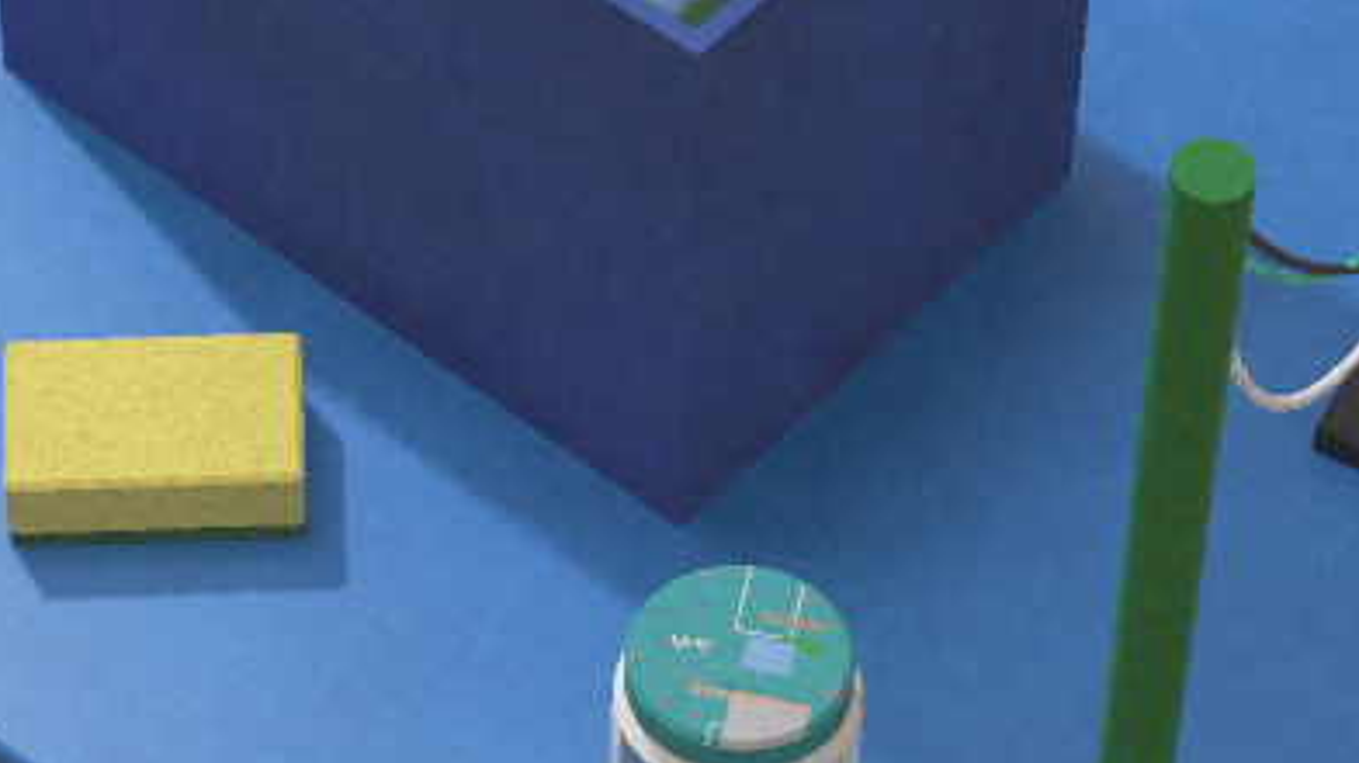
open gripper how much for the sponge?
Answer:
It's about 0.07 m across.
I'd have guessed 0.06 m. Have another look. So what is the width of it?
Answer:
Probably around 0.07 m.
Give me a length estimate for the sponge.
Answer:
Approximately 0.09 m.
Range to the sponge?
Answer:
I'd say 1.93 m.
